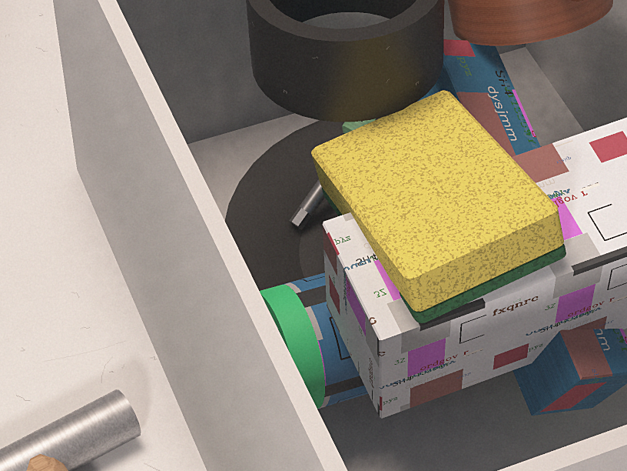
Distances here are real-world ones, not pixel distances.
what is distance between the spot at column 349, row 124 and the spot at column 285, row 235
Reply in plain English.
2.9 inches

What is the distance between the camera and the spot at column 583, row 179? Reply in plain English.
Roughly 30 inches.

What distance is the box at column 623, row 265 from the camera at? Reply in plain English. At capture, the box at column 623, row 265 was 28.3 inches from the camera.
28.3 inches, as you mentioned.

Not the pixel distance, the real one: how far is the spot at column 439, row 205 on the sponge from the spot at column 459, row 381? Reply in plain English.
Straight line: 3.5 inches.

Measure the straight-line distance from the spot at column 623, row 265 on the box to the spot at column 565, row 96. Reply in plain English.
Straight line: 10.9 inches.

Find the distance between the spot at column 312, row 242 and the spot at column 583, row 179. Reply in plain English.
It comes to 8.4 inches.

